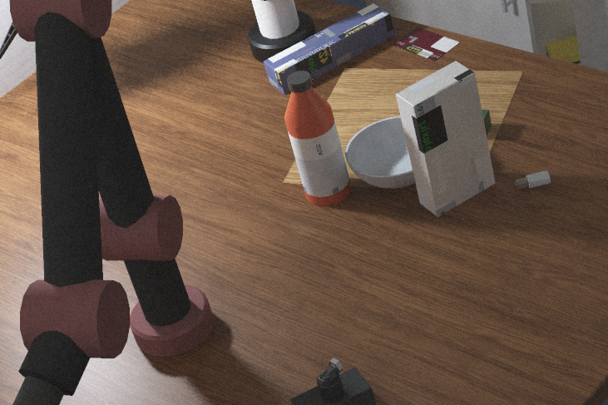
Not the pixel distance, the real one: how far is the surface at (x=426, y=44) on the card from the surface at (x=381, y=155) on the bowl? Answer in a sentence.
Measured point to point, the surface at (x=426, y=44) on the card and the surface at (x=381, y=155) on the bowl are 0.27 meters apart.
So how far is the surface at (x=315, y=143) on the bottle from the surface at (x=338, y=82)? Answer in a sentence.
As the crow flies, the surface at (x=315, y=143) on the bottle to the surface at (x=338, y=82) is 0.3 meters.
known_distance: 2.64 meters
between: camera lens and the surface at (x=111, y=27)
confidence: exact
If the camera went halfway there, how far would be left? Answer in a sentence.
Going by the figure you gave, it's 1.32 meters.
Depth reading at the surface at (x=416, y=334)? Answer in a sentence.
Measured from the camera, the surface at (x=416, y=334) is 1.92 meters away.
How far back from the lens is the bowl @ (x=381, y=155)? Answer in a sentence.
The z-distance from the camera to the bowl @ (x=381, y=155) is 2.2 meters.
